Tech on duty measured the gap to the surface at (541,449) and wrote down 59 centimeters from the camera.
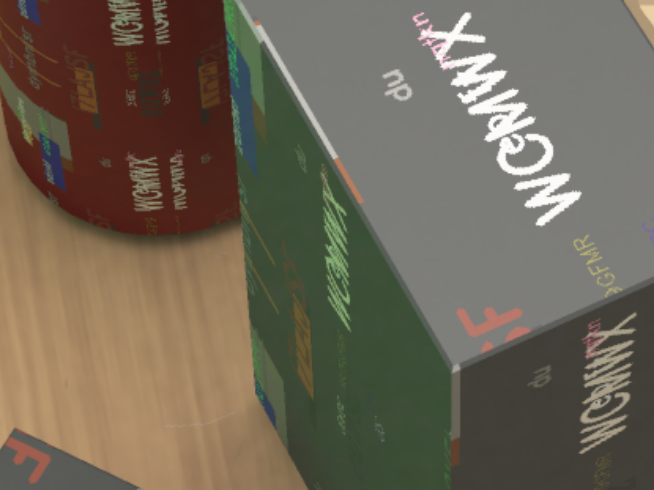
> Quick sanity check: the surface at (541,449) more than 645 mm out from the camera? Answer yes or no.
No
